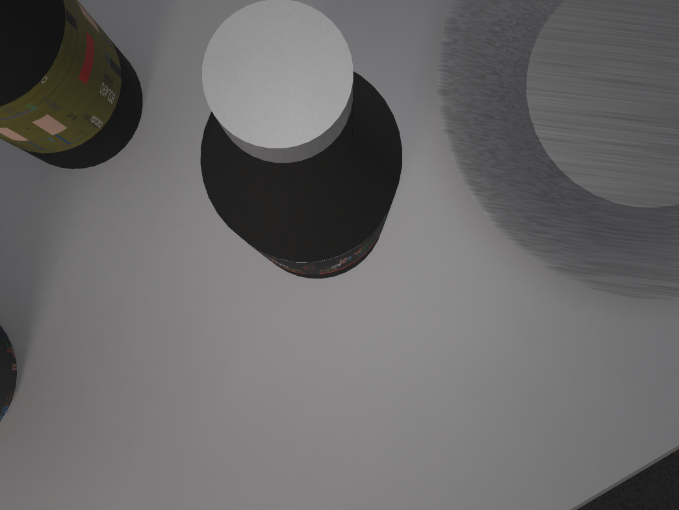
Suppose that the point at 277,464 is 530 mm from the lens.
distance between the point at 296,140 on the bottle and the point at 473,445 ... 332 mm
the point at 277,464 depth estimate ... 530 mm
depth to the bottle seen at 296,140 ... 239 mm
